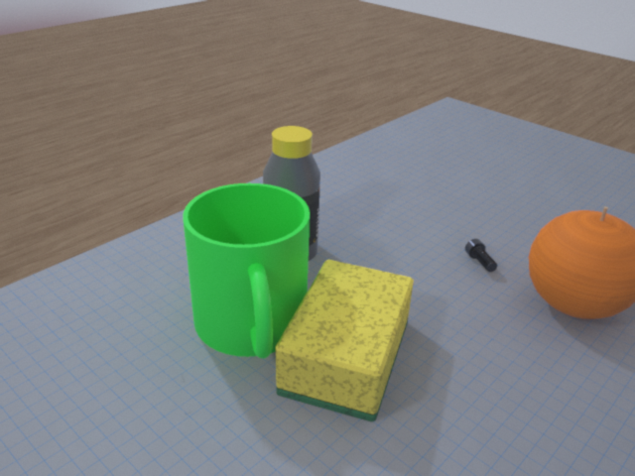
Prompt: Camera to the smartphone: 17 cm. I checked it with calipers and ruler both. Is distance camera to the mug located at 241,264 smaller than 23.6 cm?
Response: no

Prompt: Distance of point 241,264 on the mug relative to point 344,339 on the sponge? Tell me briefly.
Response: The distance is about 7.6 cm.

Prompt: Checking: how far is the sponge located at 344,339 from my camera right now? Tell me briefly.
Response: Close to 36 cm.

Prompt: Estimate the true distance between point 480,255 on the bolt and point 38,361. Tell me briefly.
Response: It's about 33.7 cm.

